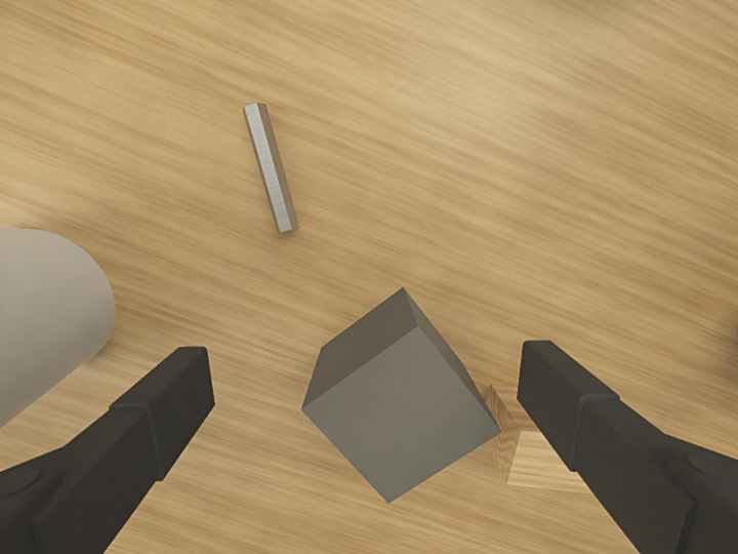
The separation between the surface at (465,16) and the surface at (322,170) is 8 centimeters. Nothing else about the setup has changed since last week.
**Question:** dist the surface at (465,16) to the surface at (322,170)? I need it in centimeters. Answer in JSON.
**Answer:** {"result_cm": 8}

